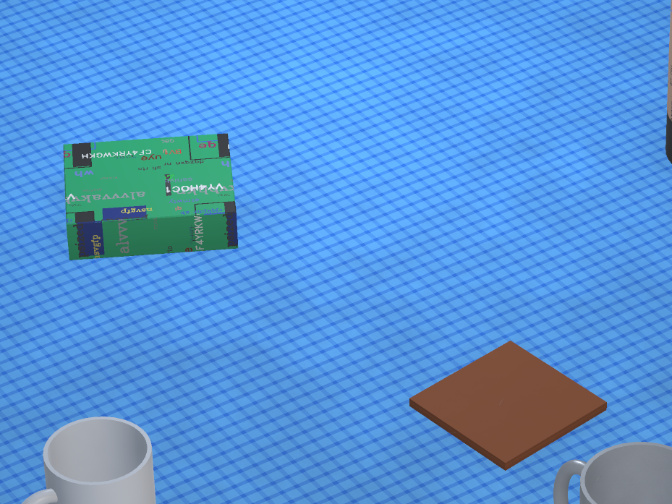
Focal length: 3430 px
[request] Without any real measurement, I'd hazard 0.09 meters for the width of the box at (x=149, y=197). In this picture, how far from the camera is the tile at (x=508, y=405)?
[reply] 2.52 meters
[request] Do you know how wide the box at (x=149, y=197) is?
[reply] 0.13 meters
